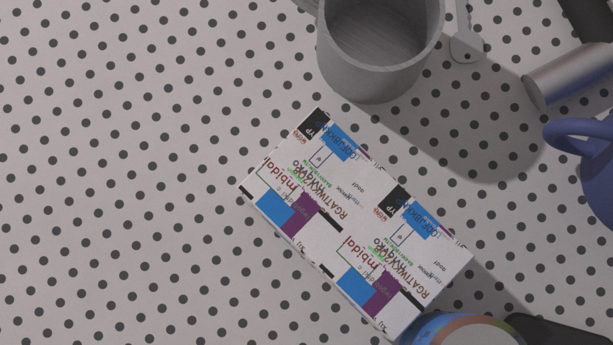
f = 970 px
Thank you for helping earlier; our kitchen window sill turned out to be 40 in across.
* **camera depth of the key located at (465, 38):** 24 in.
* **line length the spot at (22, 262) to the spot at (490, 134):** 12 in.
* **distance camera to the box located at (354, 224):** 21 in.
